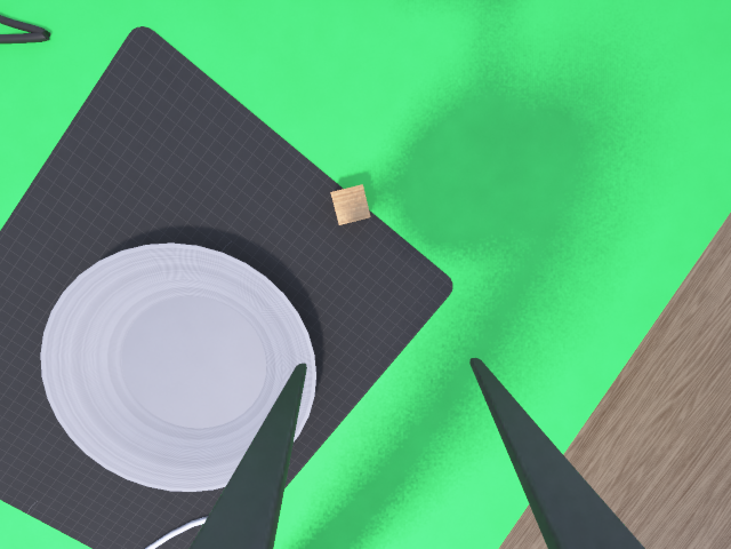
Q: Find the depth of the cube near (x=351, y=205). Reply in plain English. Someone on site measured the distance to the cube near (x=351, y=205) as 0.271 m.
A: The answer is 0.271 m.
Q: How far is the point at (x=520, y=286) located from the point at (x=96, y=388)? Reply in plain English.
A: It comes to 0.45 m.
